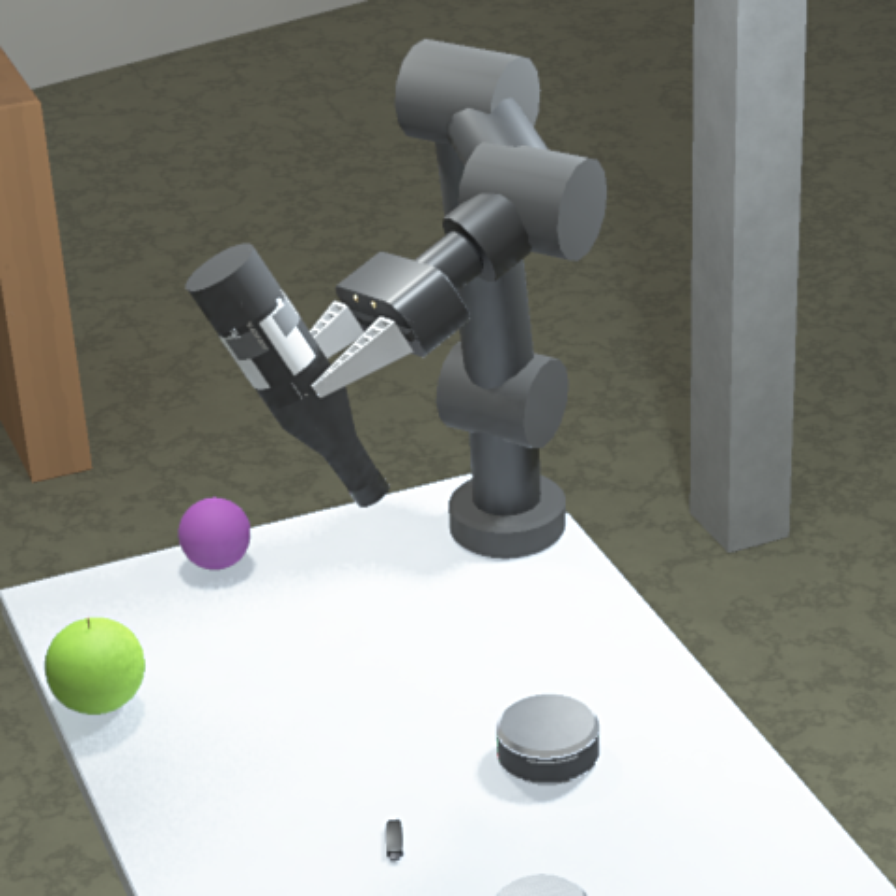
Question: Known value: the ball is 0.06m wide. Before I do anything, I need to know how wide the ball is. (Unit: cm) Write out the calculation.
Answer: Actual size = 6.0 cm (as stated)
There's nothing to calculate: the width is 6.0 cm.
